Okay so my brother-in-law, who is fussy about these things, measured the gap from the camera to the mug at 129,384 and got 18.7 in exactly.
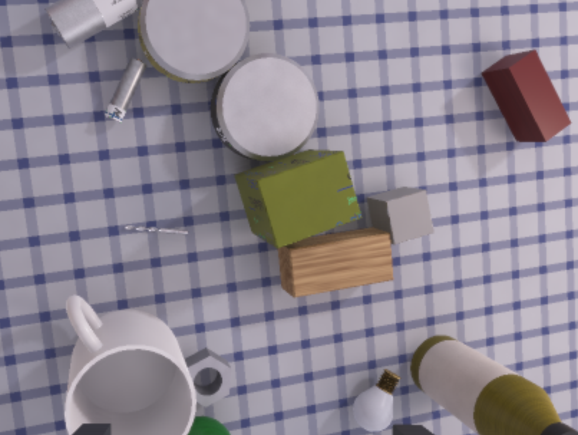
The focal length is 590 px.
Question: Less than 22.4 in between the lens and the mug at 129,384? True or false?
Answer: true

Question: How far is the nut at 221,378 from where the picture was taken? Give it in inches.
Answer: 19.1

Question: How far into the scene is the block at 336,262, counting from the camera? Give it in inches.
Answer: 19.1

